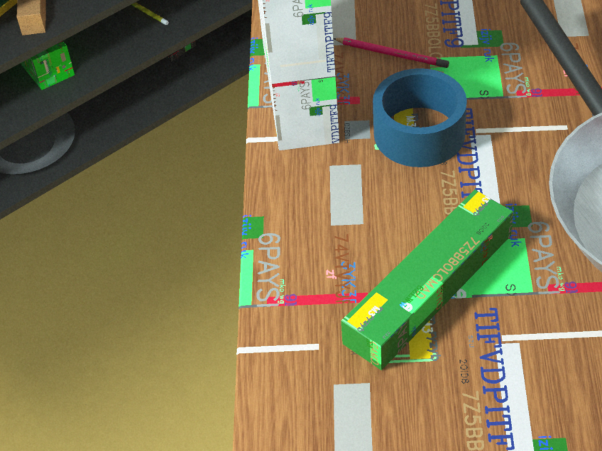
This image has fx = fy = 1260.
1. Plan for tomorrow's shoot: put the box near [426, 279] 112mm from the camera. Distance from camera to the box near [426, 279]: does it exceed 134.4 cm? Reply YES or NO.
NO
